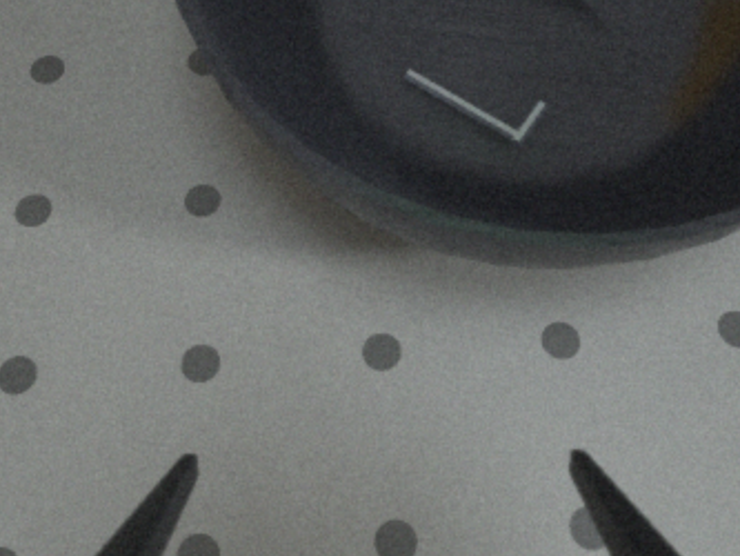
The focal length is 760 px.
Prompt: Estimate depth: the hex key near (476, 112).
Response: 234 mm

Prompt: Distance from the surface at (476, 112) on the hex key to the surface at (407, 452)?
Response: 105 mm

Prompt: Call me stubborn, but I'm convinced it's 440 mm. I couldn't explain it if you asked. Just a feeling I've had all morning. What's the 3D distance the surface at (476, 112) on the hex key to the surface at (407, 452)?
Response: 105 mm

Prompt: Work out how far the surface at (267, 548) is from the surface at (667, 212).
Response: 137 mm

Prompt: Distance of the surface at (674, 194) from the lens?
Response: 207 mm

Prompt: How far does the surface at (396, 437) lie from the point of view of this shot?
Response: 205 mm

